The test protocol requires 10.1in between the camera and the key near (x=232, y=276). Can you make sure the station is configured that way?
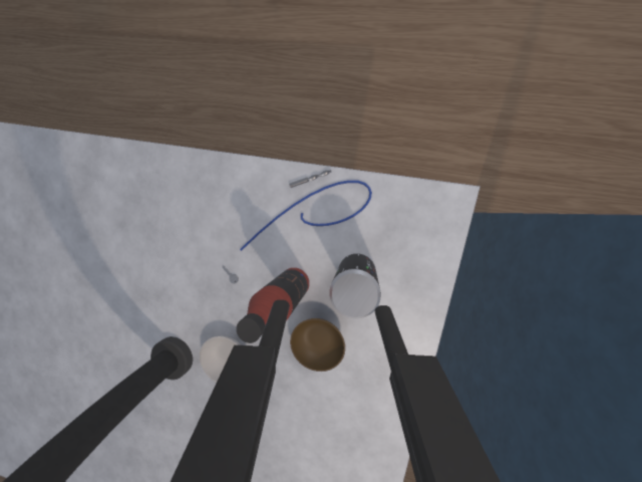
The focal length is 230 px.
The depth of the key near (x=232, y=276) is 17.9in.
